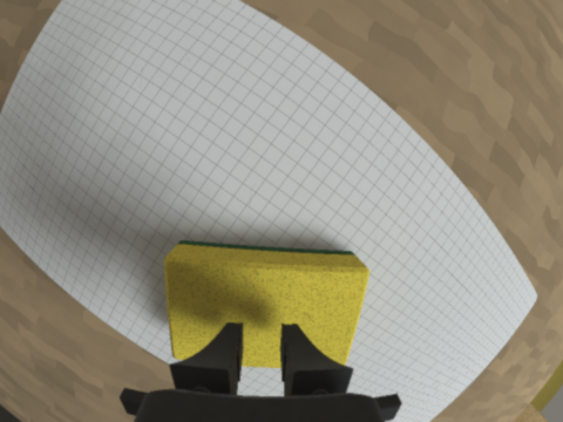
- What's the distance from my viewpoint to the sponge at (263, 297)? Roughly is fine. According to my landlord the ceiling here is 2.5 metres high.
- 0.12 metres.
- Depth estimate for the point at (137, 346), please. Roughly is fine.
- 0.16 metres.
